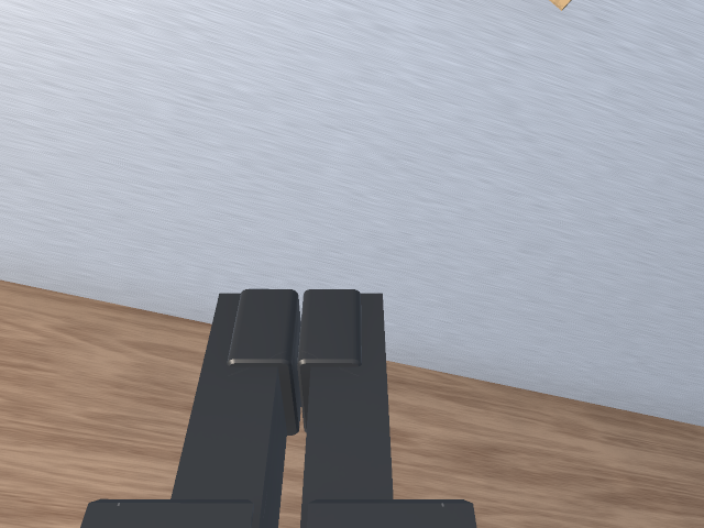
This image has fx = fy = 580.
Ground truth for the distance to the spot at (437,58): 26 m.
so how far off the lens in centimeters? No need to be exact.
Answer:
About 26 cm, going by the photo. Is 26 m a typo?
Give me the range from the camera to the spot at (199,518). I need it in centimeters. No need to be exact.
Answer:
8 cm
